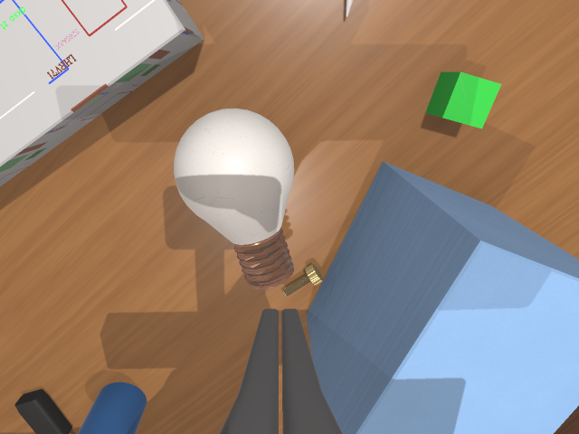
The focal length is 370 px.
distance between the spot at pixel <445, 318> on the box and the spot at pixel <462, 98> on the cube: 10.5 centimetres
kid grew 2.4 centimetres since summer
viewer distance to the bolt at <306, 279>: 21.3 centimetres
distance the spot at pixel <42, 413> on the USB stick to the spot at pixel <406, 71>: 29.9 centimetres
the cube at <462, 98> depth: 16.7 centimetres
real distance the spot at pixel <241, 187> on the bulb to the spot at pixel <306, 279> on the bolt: 8.9 centimetres
